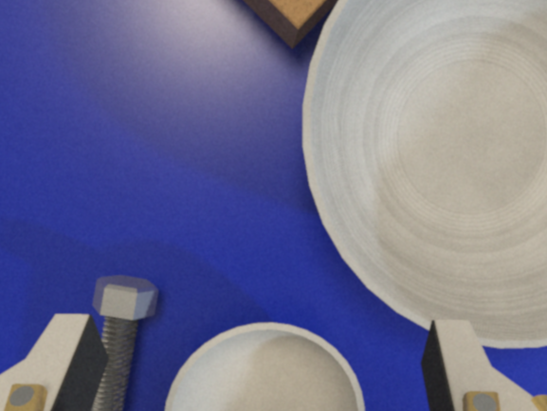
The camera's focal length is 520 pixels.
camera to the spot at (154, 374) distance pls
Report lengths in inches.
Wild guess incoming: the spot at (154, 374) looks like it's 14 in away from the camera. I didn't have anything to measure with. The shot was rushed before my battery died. 10.4
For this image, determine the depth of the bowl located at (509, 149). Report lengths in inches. 10.2
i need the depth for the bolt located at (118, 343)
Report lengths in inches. 9.6
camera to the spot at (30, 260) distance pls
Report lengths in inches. 10.2
